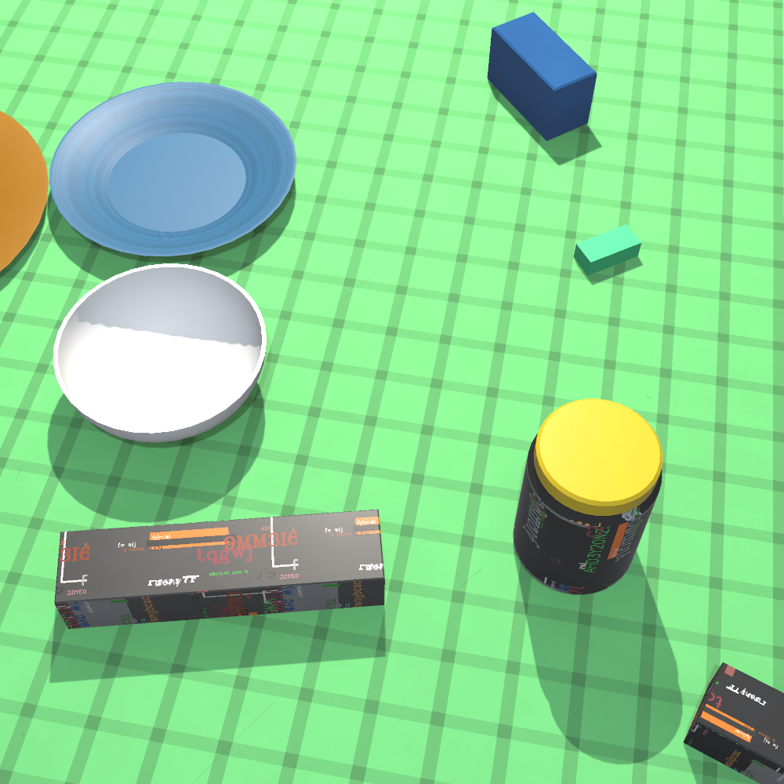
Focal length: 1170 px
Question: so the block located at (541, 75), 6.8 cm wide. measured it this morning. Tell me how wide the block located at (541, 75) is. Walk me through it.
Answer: Real size = 6.8 cm, as given
Answer: 6.8 cm
